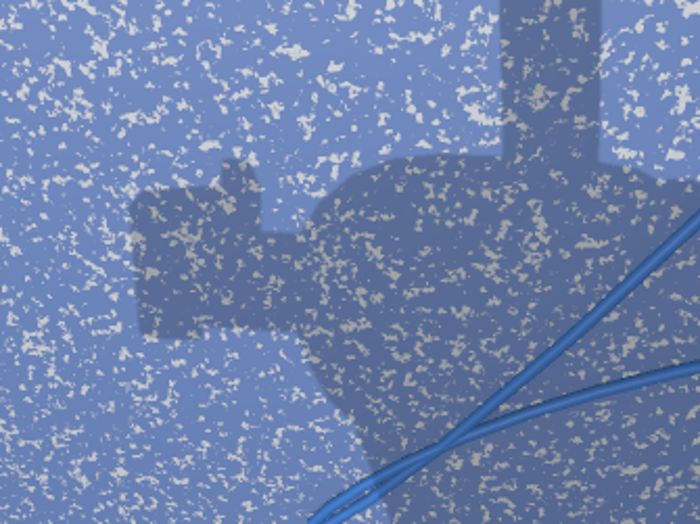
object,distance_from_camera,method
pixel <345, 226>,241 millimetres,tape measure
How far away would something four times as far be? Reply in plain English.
Going by the figure you gave, it's 964 millimetres.

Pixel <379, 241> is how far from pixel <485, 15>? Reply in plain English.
It comes to 56 millimetres.

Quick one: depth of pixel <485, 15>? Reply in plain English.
213 millimetres.

